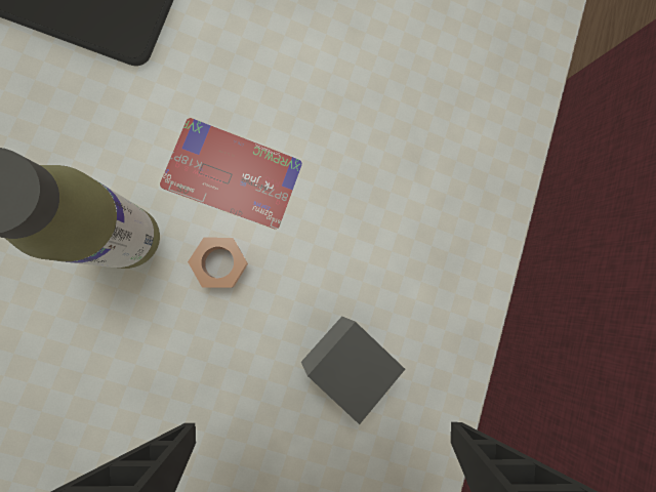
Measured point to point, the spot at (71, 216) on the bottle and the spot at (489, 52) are 32 centimeters apart.
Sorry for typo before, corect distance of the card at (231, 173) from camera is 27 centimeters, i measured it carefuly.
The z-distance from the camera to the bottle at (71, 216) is 15.3 centimeters.
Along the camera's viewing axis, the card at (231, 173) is 27 centimeters out.
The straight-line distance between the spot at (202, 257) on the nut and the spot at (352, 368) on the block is 11.6 centimeters.
